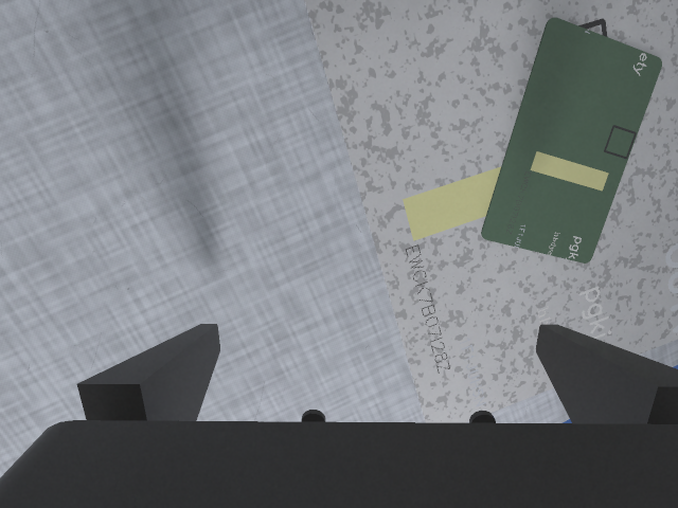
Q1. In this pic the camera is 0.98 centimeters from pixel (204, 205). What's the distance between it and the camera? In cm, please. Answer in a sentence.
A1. It looks closer to 14.6 centimeters, so I'd double-check that 0.98 centimeters.

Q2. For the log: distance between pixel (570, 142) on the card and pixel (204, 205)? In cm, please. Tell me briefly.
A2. Around 14.4 centimeters, point to point.

